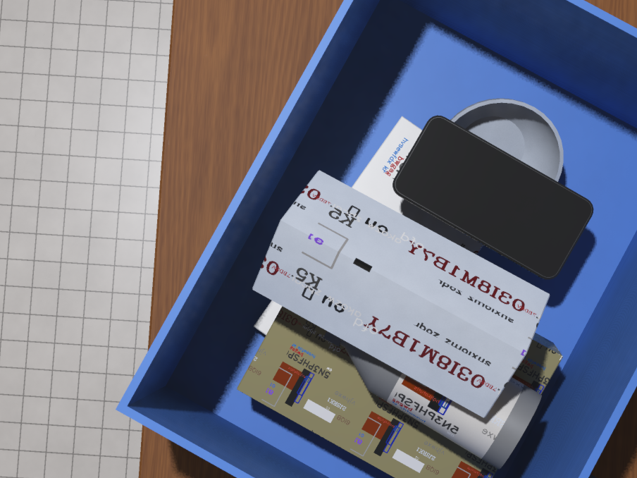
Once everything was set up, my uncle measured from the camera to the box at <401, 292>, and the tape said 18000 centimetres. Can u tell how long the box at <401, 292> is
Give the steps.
18000 centimetres can't be right, so I'll go by the picture.
Depth ≈ 83.5 cm
Endpoints: (278, 225), (522, 359)
Apparent span = √((522 - 278)² + (359 - 225)²) = 278 px
Focal length ≈ 1230 px
Physical span = depth · apparent span / focal length = 83.5 · 278 / 1230 = 18.9 cm
